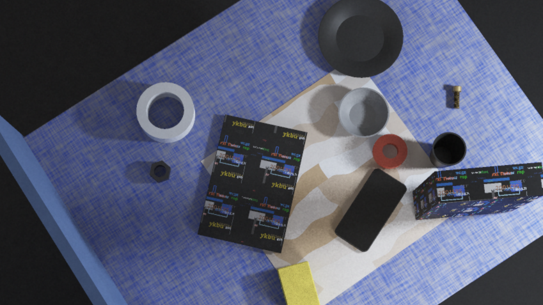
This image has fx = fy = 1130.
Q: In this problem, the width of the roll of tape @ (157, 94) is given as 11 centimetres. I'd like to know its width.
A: 11 centimetres
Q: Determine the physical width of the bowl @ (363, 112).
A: 10 centimetres wide.
